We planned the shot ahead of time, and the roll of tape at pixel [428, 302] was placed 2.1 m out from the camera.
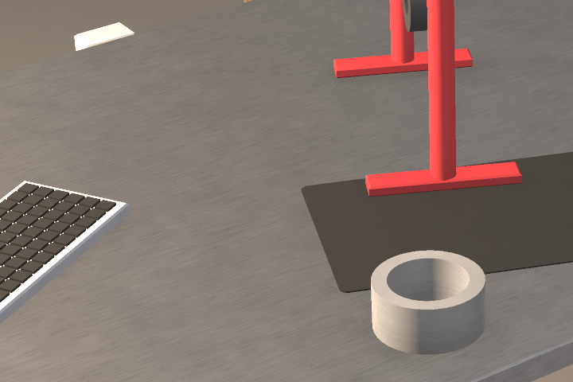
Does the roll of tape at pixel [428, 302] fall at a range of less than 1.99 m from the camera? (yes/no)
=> No.
